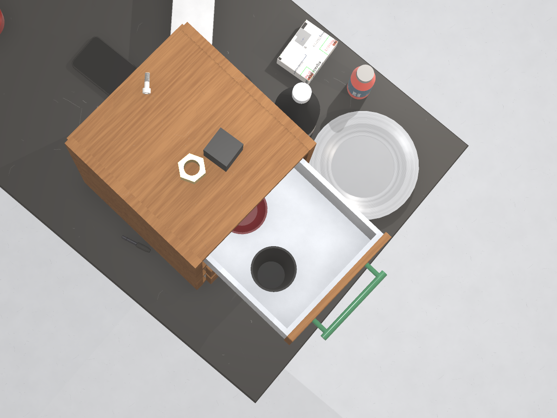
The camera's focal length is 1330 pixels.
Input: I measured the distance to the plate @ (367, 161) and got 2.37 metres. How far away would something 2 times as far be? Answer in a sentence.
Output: That comes to 4.74 metres.
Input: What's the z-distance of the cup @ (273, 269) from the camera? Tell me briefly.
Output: 2.1 metres.
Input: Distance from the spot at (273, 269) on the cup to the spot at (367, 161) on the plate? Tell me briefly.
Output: Straight line: 0.37 metres.
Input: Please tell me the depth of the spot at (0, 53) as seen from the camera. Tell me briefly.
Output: 2.37 metres.
